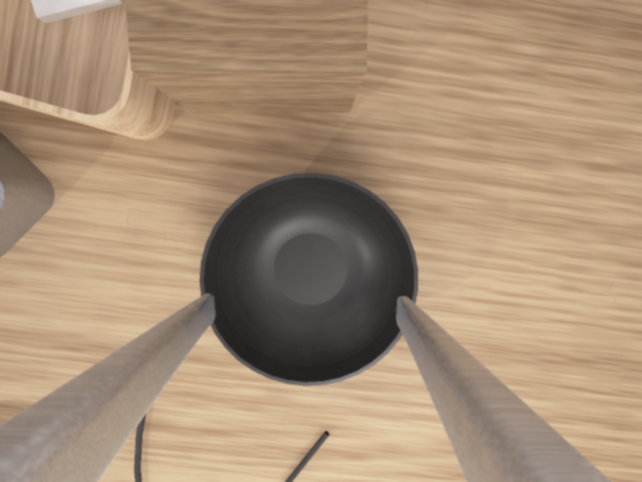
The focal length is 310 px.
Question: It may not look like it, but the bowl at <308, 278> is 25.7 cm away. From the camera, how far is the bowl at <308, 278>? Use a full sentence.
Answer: The range from the camera to the bowl at <308, 278> is 25.7 cm.

